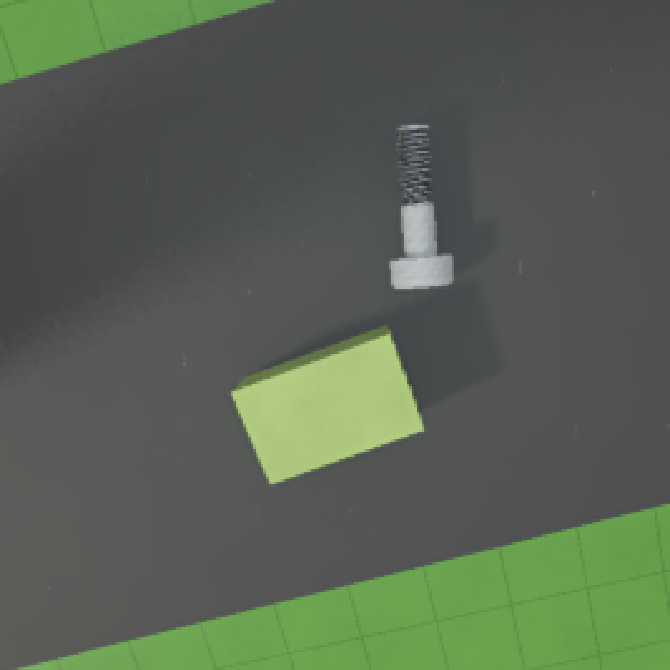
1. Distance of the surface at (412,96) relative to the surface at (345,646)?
Approximately 298 millimeters.
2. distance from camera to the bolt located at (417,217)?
Approximately 392 millimeters.
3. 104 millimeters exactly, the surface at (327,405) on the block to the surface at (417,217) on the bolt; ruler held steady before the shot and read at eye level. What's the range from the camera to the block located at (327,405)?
Approximately 404 millimeters.
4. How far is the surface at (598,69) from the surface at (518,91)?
Approximately 41 millimeters.
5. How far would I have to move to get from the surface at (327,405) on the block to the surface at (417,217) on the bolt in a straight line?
104 millimeters.
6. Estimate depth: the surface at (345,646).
Approximately 469 millimeters.
